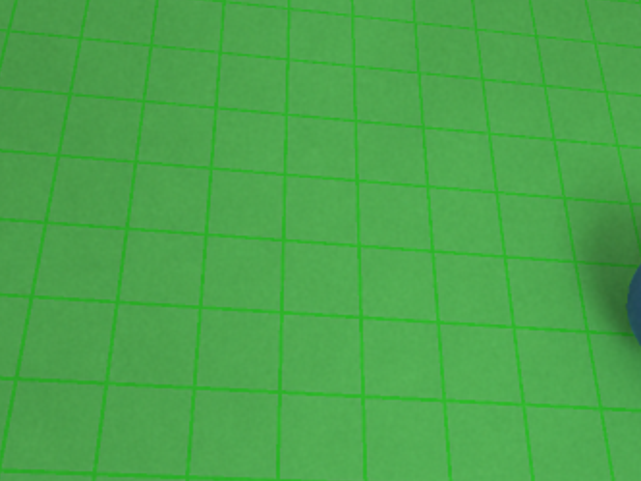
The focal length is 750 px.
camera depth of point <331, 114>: 23.7 cm
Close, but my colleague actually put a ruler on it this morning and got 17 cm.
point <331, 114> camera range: 17 cm
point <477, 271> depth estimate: 15.8 cm
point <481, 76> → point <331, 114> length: 4 cm
